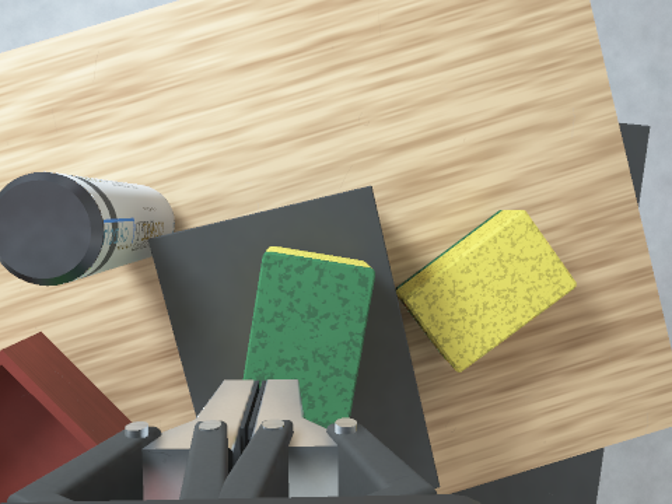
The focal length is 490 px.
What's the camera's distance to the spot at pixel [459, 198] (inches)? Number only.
14.5

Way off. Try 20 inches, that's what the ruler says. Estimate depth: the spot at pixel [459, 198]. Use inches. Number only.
20

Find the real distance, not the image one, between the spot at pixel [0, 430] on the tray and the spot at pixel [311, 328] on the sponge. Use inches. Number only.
15.2

